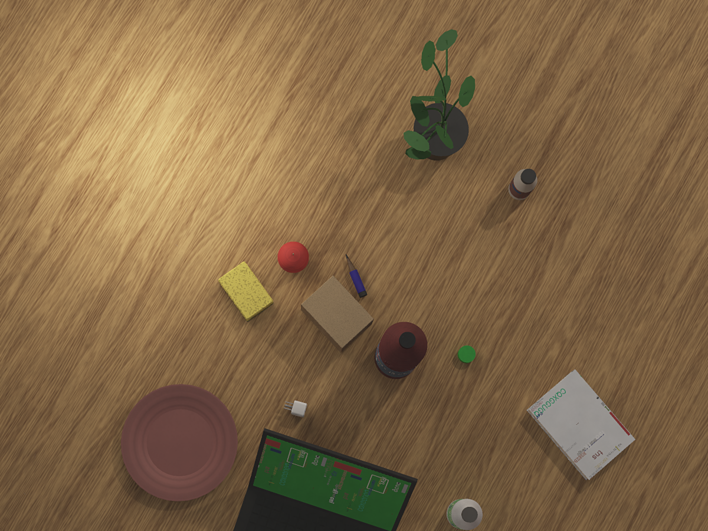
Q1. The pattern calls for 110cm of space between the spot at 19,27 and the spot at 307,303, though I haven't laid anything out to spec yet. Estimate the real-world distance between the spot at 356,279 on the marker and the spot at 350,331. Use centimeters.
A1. Approx. 14 cm

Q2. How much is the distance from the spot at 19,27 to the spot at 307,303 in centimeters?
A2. Approx. 86 cm

